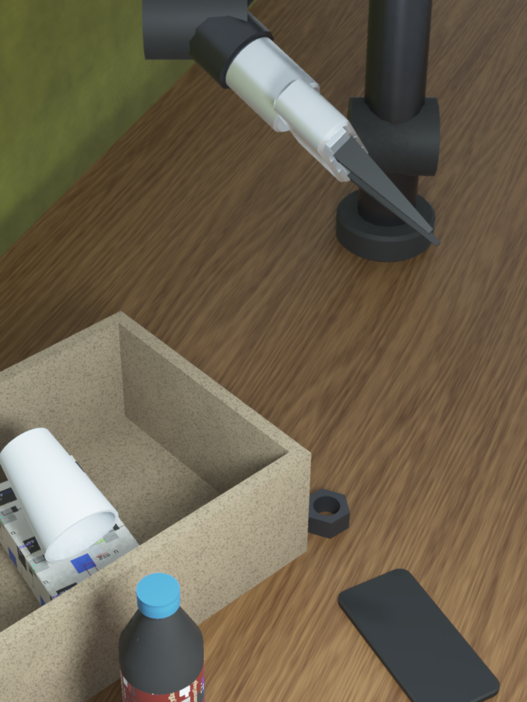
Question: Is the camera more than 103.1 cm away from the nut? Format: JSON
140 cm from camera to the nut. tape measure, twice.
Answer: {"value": true}

